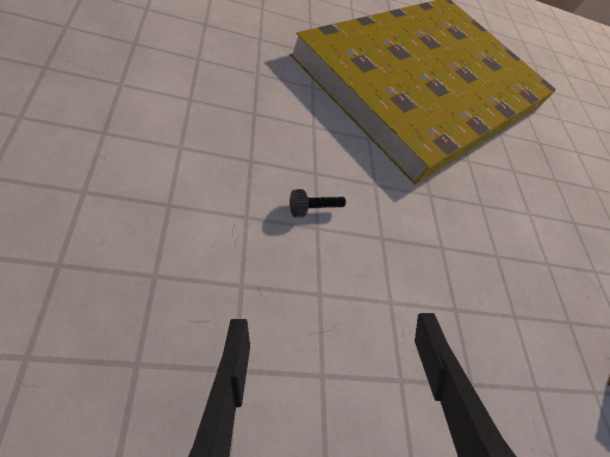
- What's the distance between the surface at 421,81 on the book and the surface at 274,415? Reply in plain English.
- Close to 12.5 inches.
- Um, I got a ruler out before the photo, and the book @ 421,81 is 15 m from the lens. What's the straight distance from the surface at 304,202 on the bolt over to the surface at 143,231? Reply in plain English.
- About 4 inches.
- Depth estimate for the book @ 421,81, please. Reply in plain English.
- 15 m can't be right. It looks like about 15.3 inches.
